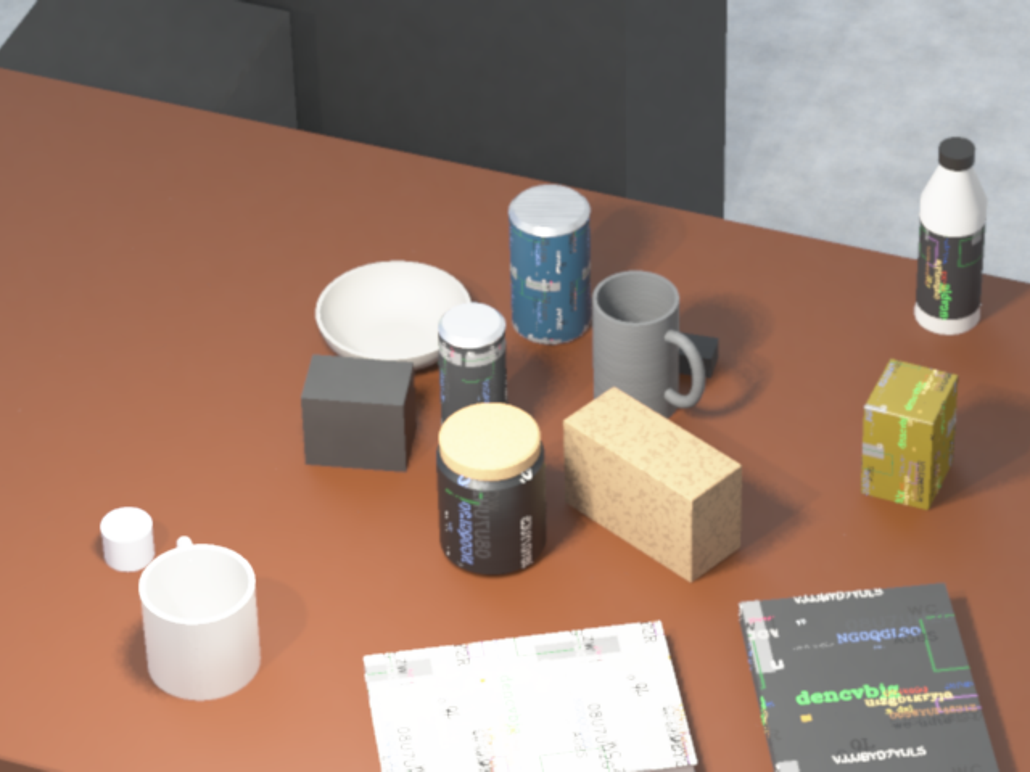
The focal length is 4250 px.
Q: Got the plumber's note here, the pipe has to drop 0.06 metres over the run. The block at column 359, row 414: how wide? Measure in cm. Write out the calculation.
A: Depth ~ 337.0 cm
Opposite edges: (302, 409), (416, 417)
Size in the image = sqrt((416 - 302)**2 + (417 - 409)**2) = 114 px
Physical size = depth * size in the image / focal length = 337.0 * 114 / 4250 = 9.0 cm
